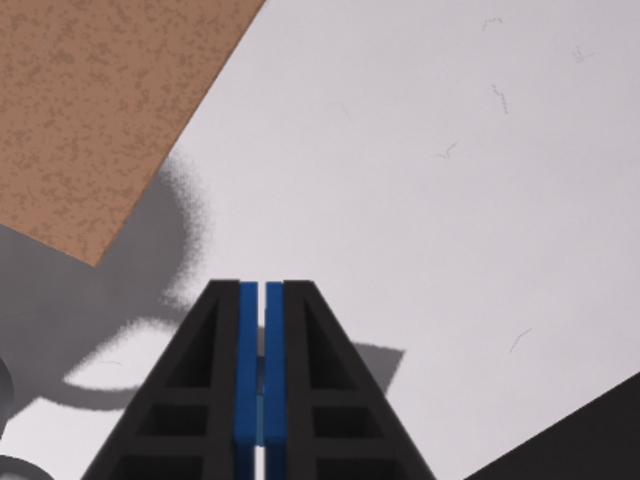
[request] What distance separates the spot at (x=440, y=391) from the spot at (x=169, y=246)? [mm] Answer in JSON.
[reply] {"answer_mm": 115}
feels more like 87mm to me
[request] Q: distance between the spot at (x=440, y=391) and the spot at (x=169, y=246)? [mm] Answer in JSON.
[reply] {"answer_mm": 115}
